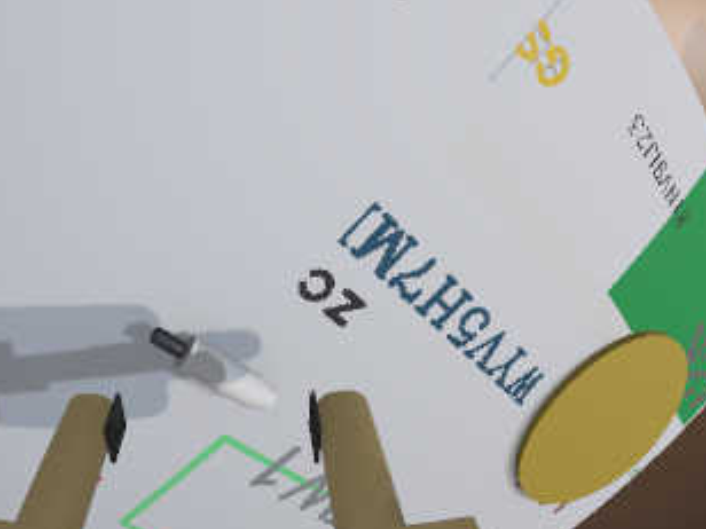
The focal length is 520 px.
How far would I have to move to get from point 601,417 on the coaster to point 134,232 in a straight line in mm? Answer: ~202 mm
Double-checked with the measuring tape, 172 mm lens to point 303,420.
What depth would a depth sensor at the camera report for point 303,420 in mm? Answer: 172 mm
